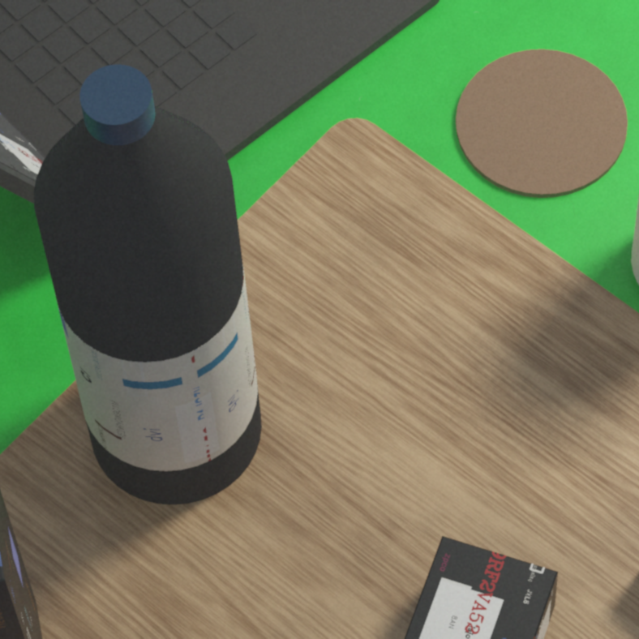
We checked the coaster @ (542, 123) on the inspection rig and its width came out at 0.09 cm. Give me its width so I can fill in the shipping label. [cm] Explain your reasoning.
0.09 cm can't be right, so I'll go by the picture.
Distance ≈ 152.9 cm
Edges: (456, 123), (627, 123)
Apparent span = 627 - 456 = 171 px
Focal length ≈ 2810 px
True span = distance × apparent span / focal length = 152.9 × 171 / 2810 = 9.3 cm
